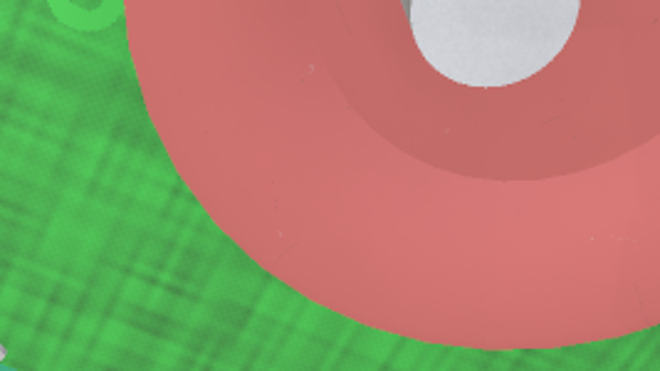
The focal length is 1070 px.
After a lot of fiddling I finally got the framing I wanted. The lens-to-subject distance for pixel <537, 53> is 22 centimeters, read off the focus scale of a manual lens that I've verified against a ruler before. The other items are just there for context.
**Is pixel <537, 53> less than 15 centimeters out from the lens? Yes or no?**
No.

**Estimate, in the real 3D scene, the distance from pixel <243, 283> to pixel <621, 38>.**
Approximately 10.7 centimeters.

